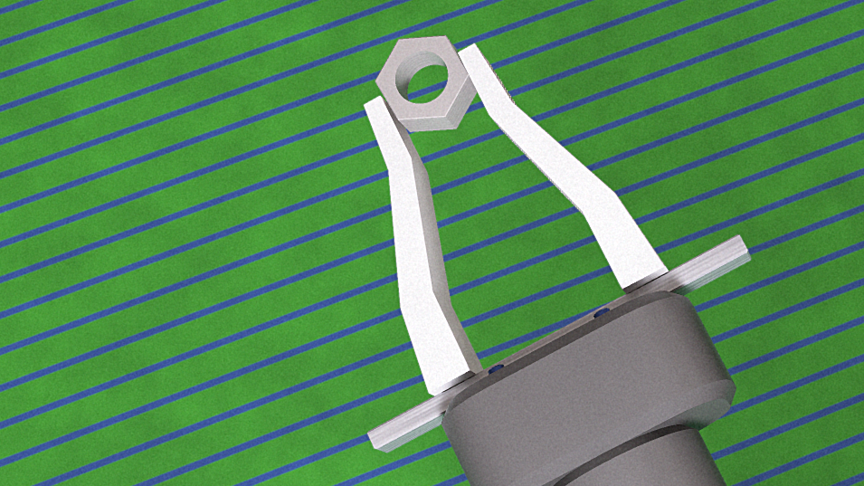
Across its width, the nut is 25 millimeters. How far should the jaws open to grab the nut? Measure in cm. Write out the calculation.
Actual span ≈ 2.5 cm (from the question)
There's nothing to calculate: the width is 2.5 cm.
